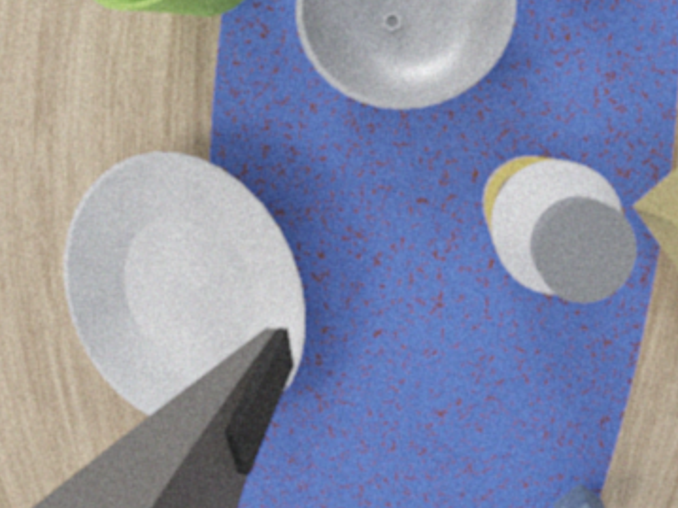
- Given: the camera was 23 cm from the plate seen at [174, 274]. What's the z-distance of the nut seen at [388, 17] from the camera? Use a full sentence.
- The depth at the nut seen at [388, 17] is 18.2 cm.
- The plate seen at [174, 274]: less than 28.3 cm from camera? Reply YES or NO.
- YES.
